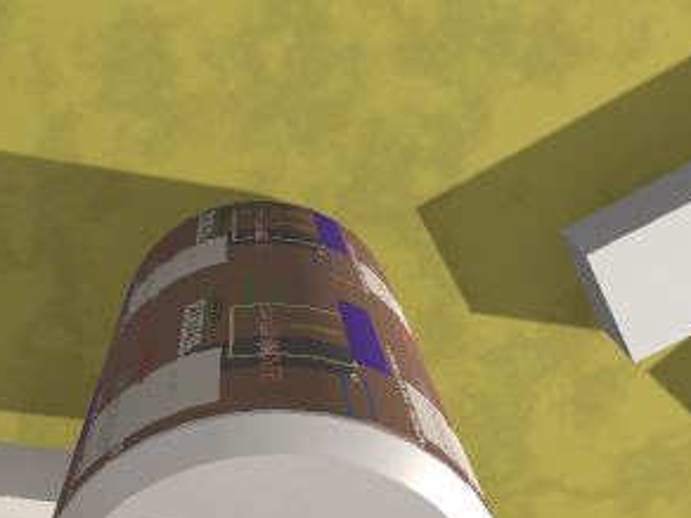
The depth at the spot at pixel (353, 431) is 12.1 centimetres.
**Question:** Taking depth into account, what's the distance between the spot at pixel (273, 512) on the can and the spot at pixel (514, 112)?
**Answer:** 14.6 centimetres

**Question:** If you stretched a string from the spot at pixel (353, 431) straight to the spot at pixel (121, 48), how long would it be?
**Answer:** 13.5 centimetres

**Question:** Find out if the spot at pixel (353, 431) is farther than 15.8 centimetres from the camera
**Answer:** No

